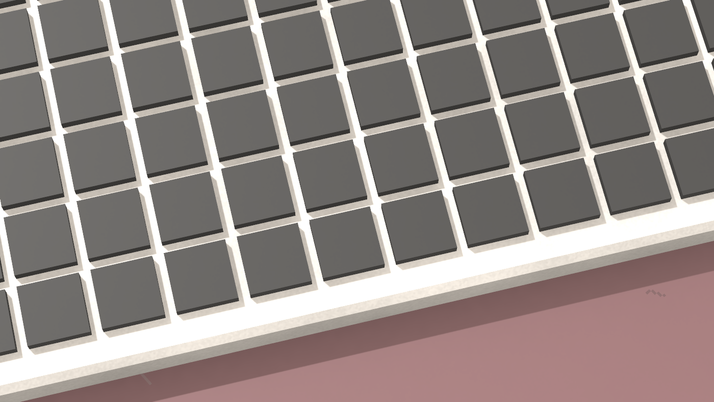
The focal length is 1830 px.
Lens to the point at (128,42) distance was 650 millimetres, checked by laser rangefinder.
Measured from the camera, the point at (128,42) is 650 millimetres away.
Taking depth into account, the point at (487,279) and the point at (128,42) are 153 millimetres apart.
